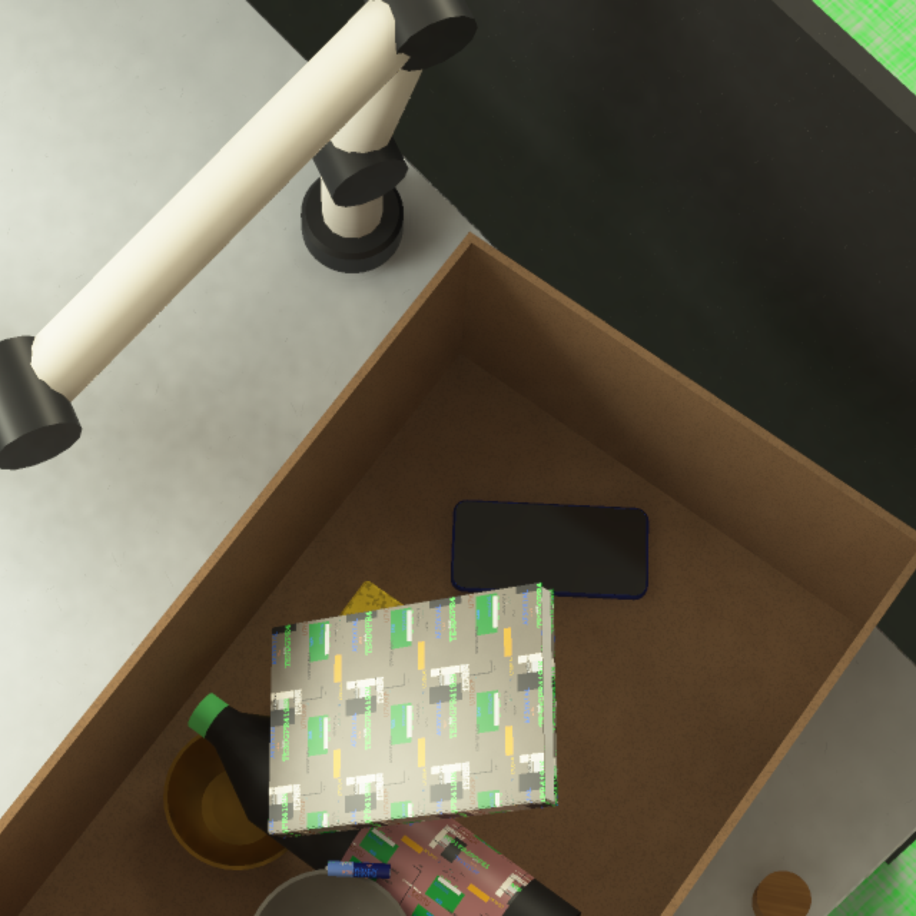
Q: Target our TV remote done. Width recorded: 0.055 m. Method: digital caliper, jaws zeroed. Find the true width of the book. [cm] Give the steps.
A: Depth ≈ 172.3 cm
Edge pixels: (399, 607), (424, 821)
Span in pixels = √((424 - 399)² + (821 - 607)²) = 215 px
Focal length ≈ 2510 px
Real span = depth × span in pixels / focal length = 172.3 × 215 / 2510 = 14.8 cm
